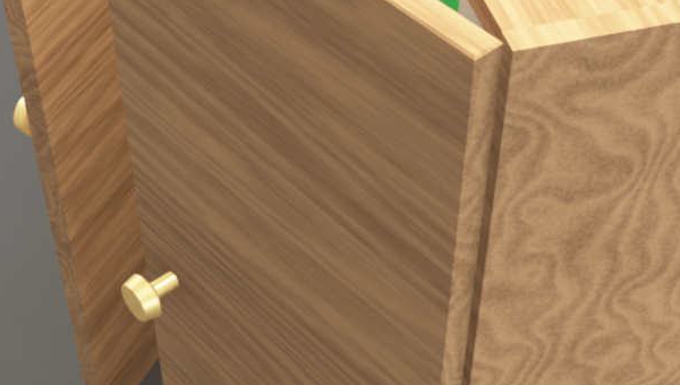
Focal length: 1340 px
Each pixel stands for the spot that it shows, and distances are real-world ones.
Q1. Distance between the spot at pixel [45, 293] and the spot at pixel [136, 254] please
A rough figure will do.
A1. 19 centimeters.

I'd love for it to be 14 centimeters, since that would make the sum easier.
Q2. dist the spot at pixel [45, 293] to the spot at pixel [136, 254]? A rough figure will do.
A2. 19 centimeters.

